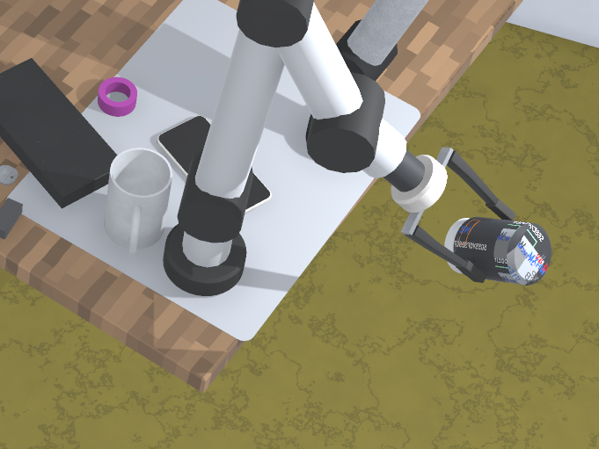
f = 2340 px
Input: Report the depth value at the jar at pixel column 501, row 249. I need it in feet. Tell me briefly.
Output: 9 feet.
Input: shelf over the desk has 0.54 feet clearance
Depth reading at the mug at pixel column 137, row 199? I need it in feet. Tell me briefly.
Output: About 9 feet.
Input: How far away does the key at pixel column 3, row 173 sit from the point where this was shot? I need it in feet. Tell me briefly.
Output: Its depth is about 9 feet.
